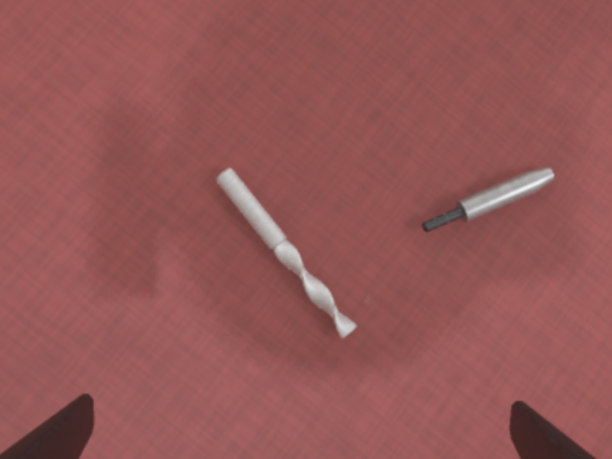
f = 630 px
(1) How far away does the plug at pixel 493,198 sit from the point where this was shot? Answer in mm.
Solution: 204 millimeters
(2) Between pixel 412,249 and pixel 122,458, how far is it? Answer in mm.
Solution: 112 millimeters
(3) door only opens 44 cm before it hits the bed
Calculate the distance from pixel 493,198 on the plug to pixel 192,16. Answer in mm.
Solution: 115 millimeters
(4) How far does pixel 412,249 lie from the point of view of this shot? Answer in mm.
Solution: 207 millimeters
